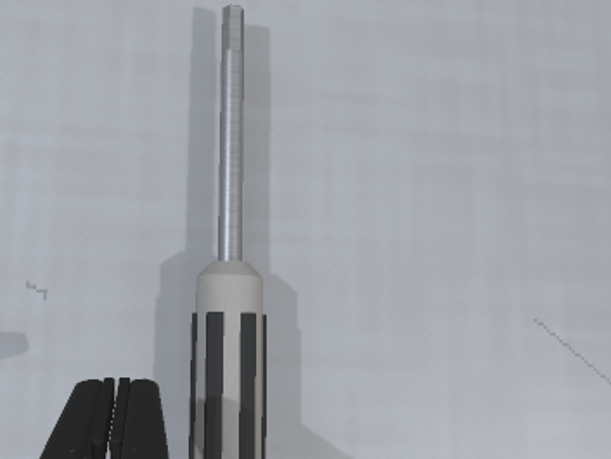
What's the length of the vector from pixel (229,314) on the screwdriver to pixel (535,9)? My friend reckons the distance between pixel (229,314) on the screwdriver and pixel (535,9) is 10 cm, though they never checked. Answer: Roughly 11 cm.
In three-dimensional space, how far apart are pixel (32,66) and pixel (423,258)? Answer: Roughly 9 cm.
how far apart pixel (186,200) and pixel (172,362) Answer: Roughly 3 cm.
